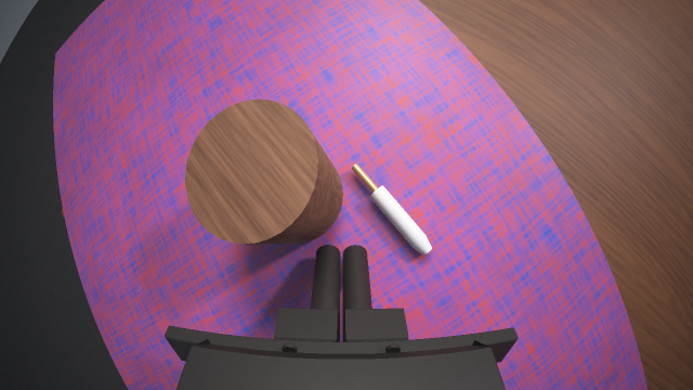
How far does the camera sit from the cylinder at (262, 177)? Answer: 0.099 m
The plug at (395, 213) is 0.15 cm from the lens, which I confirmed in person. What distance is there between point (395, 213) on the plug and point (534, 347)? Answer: 0.113 m
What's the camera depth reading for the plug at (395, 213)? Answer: 0.15 cm can't be right. It looks like about 0.146 m.
